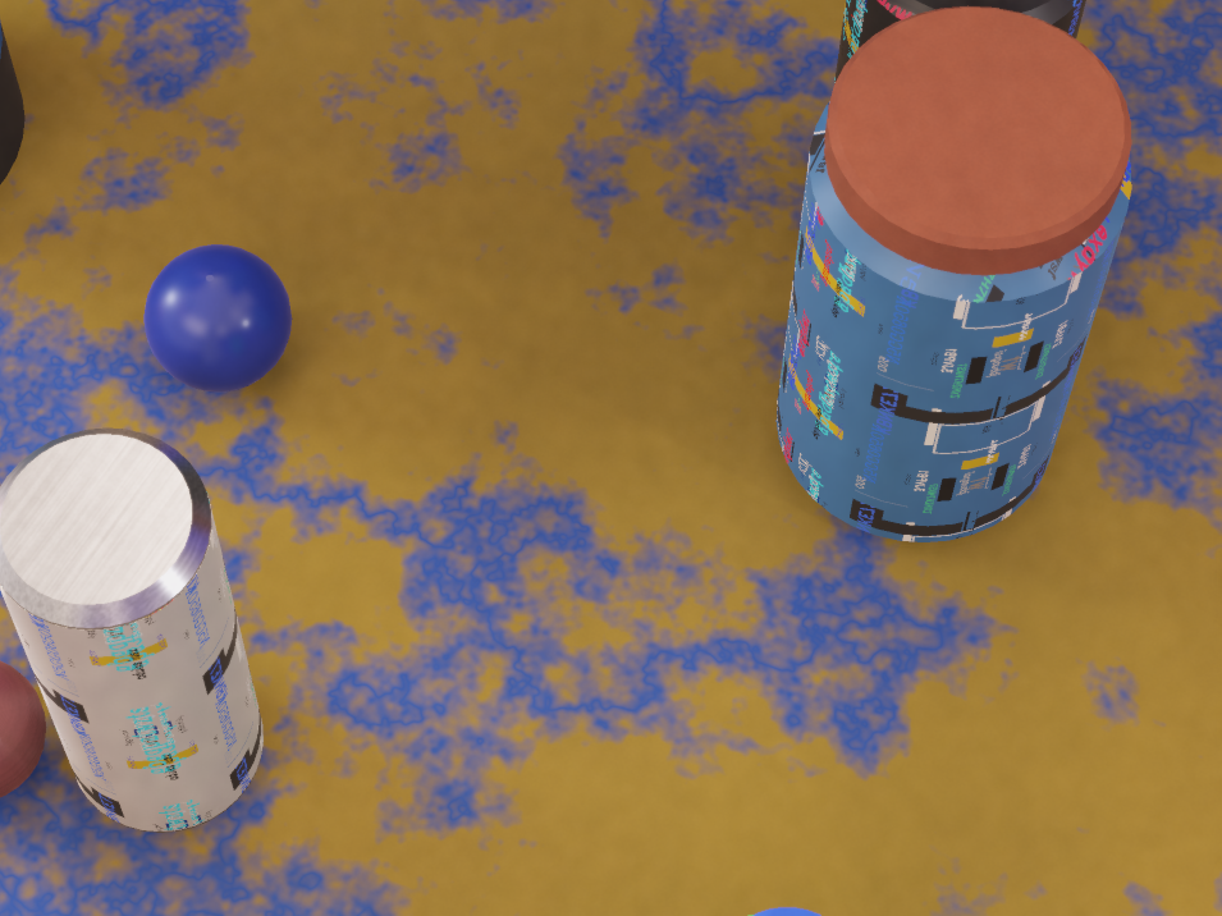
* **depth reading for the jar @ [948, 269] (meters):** 0.655
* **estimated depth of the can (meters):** 0.632
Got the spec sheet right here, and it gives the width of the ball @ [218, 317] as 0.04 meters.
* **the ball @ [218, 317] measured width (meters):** 0.04
